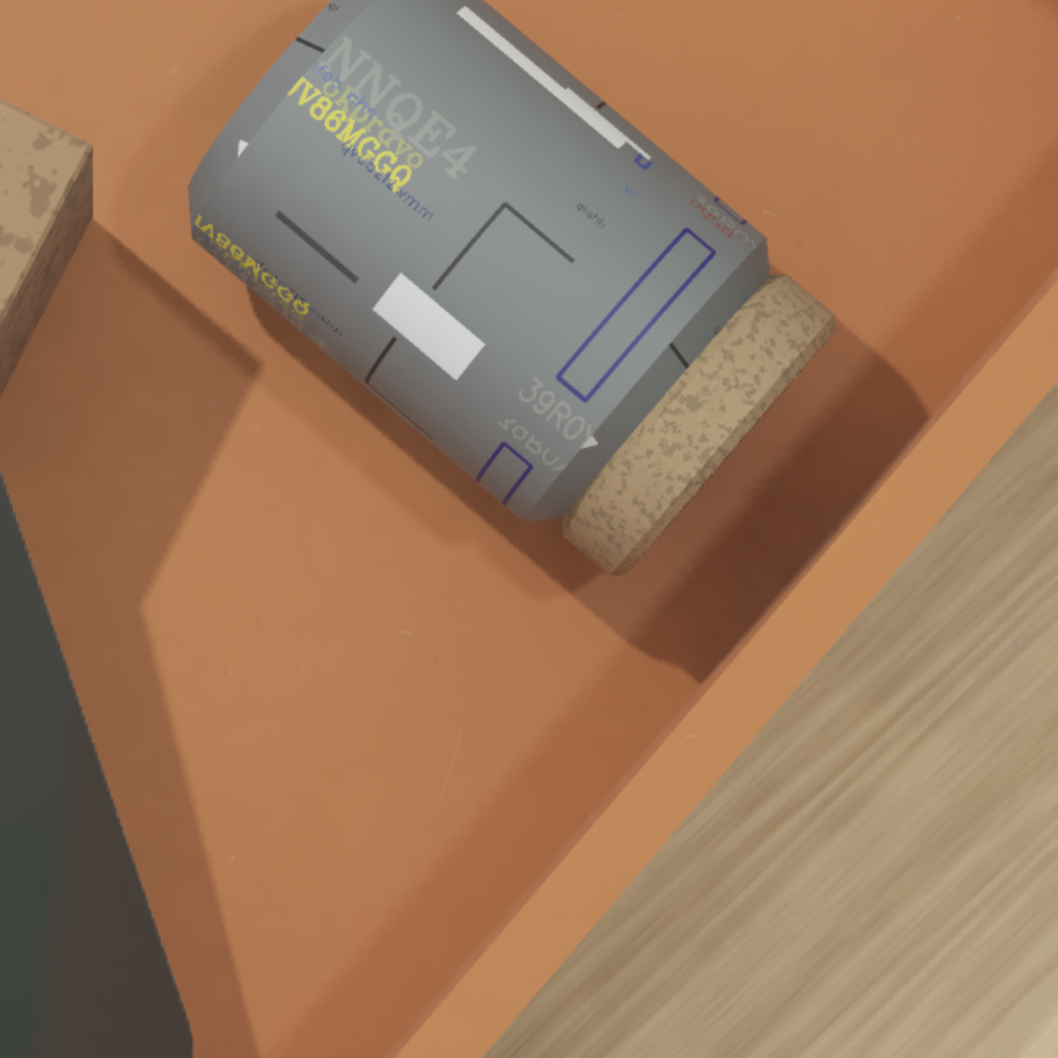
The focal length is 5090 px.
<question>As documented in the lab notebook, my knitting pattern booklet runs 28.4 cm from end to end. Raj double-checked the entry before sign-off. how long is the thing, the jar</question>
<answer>10.4 cm</answer>
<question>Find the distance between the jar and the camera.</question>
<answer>88.2 cm</answer>
